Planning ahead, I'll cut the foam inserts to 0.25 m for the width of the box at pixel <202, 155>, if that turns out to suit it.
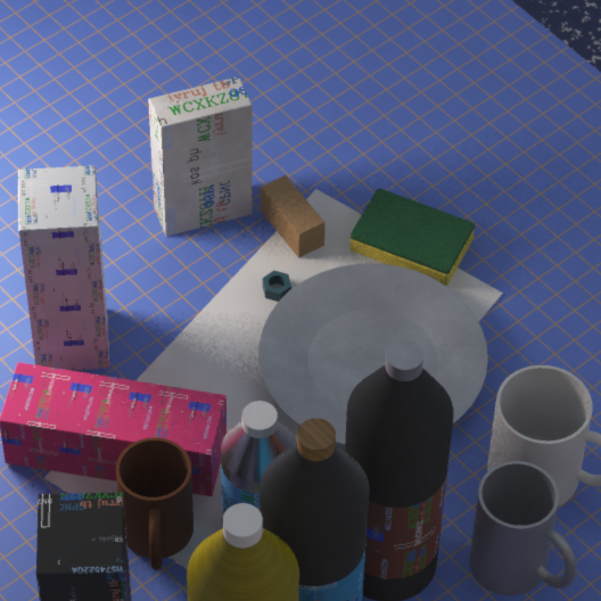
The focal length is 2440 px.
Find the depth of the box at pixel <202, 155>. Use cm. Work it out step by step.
Physical size ≈ 9.7 cm
Edges: (151, 159), (251, 153)
Apparent size = √((251 − 151)² + (159 − 153)²) = 100 px
Depth = focal length × physical size ÷ apparent size = 2440 × 9.7 ÷ 100 = 236.7 cm
